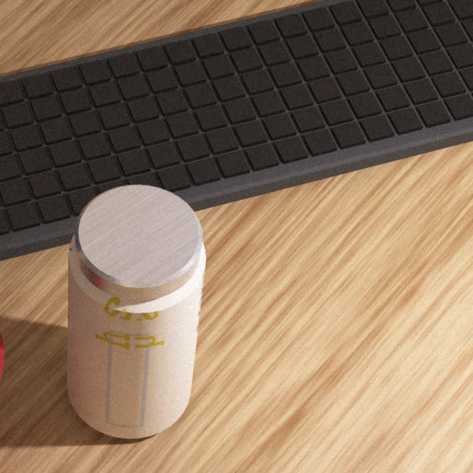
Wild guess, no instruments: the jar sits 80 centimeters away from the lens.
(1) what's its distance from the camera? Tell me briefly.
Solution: Depth: 91 centimeters.
